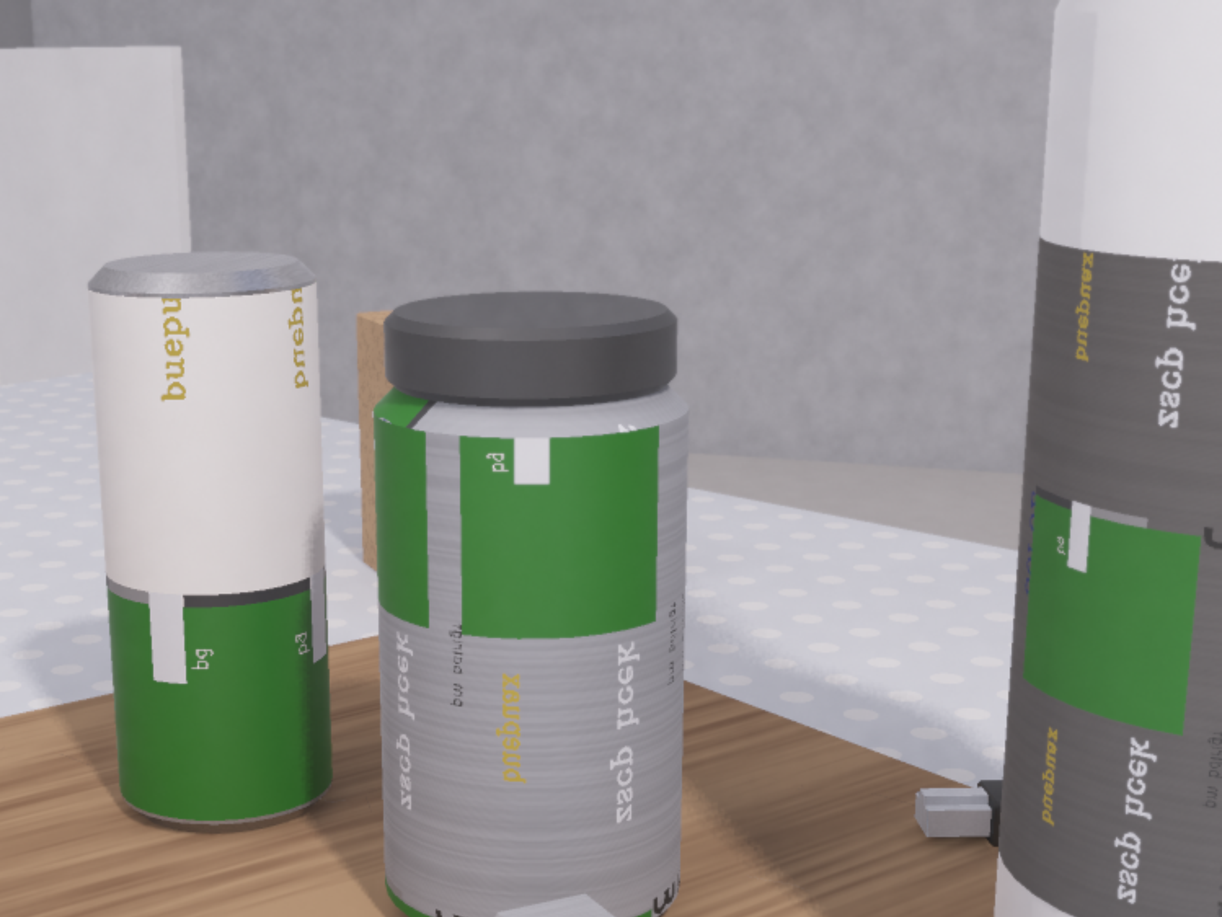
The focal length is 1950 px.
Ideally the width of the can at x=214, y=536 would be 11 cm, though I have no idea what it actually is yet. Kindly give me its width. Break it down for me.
Distance ≈ 45.9 cm
Opposite edges: (104, 547), (324, 537)
Apparent size = √((324 − 104)² + (547 − 537)²) = 220 px
True size = distance × apparent size ÷ focal length = 45.9 × 220 ÷ 1950 = 5.2 cm
